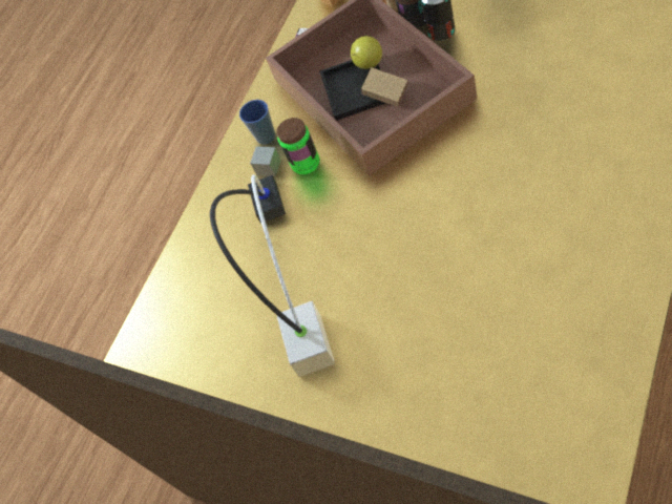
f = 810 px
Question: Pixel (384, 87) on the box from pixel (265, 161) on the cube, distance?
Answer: I get 31 cm.

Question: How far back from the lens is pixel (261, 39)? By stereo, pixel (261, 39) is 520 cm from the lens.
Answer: Using the given value, 520 cm.

